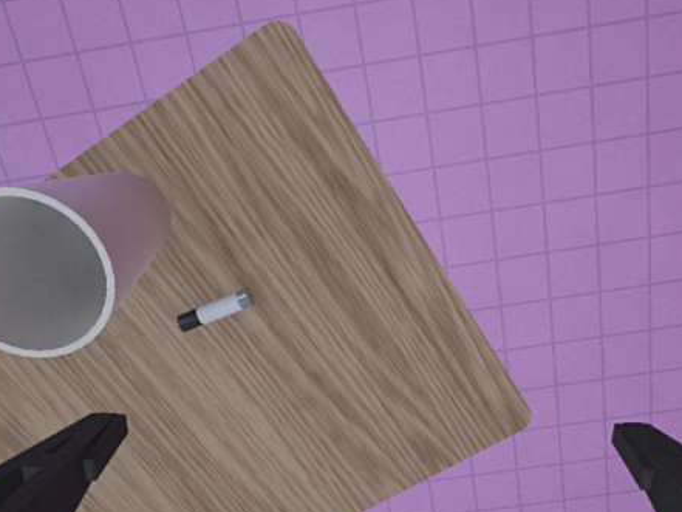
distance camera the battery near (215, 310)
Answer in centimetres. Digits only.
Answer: 34.7
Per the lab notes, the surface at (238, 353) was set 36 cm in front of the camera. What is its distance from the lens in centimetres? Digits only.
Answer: 36
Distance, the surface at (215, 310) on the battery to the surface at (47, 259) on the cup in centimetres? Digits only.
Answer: 8.6
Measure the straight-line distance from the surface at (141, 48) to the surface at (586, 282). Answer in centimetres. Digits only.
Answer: 26.3
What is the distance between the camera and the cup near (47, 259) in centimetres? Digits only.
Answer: 30.3
